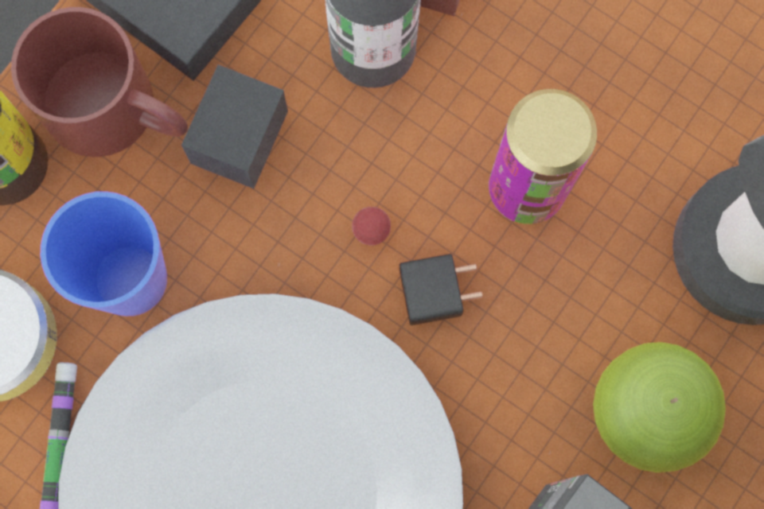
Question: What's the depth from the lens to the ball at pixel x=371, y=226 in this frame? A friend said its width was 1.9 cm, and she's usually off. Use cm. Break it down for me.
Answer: True size: about 2.5 cm
Edges: (352, 226), (390, 226)
Size in pixels = 390 - 352 = 38 px
Focal length: about 1310 px
Depth = focal length * true size / size in pixels = 1310 * 2.5 / 38 = 86.2 cm
